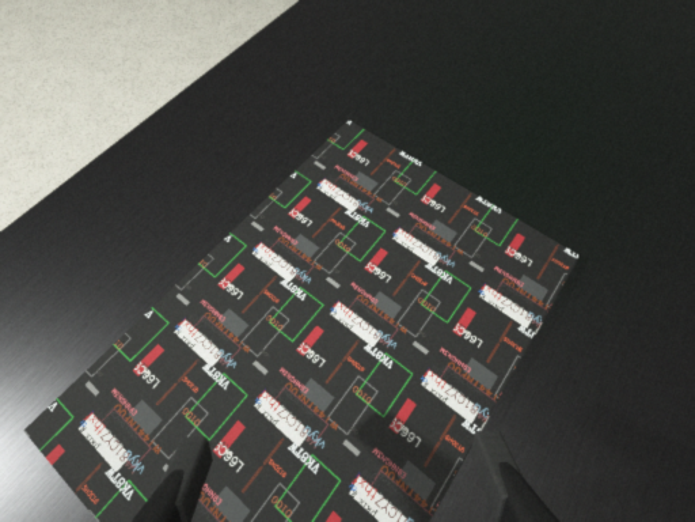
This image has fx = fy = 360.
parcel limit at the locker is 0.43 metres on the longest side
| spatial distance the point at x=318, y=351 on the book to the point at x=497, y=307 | 0.095 metres |
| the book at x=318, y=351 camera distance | 0.176 metres |
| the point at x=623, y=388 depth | 0.18 metres |
